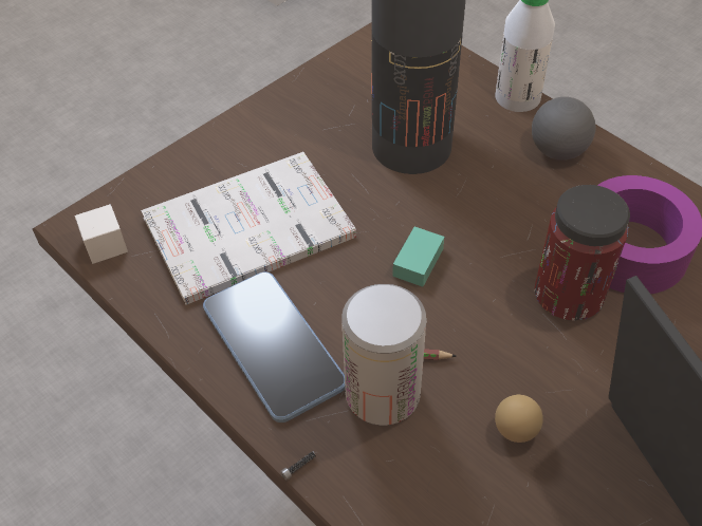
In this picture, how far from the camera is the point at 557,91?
Somewhere near 210.4cm.
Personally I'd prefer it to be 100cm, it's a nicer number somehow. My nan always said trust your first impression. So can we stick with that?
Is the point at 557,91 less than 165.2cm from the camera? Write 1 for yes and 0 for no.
0
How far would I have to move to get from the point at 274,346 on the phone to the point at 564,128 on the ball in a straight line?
They're about 37.5cm apart.
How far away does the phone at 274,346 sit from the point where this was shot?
Close to 80.3cm.
